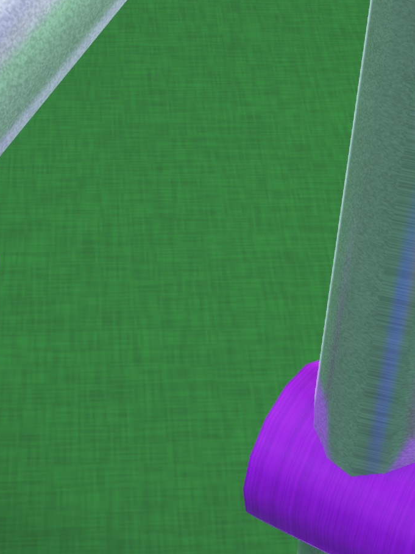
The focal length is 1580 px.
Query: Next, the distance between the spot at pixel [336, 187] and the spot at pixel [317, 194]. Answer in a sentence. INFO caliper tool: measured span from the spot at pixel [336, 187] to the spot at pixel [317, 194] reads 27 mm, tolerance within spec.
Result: A straight line from the spot at pixel [336, 187] to the spot at pixel [317, 194] would be 27 mm long.
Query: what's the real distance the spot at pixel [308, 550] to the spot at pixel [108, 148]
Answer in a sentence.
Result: The spot at pixel [308, 550] and the spot at pixel [108, 148] are 793 mm apart.
